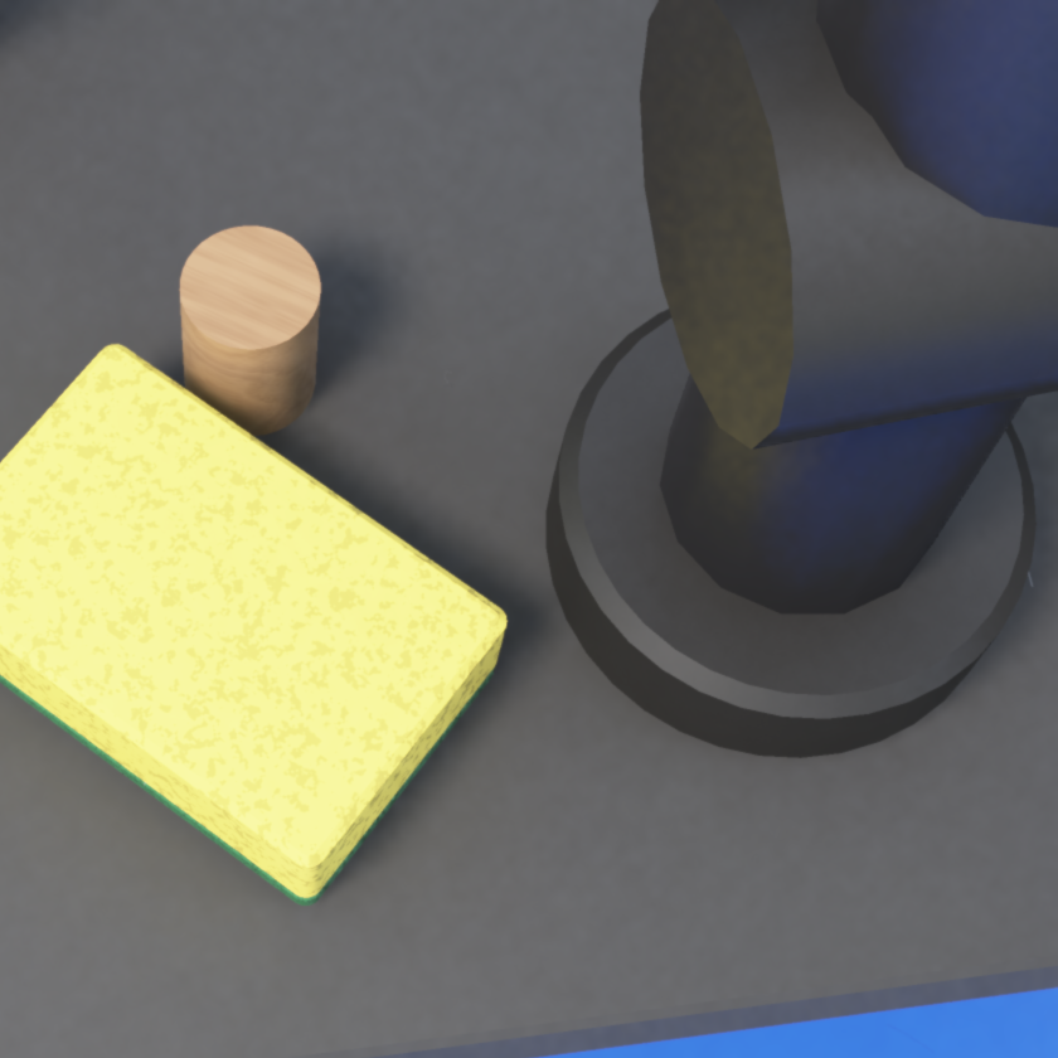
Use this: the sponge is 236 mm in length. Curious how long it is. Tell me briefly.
That's given as 236 mm.
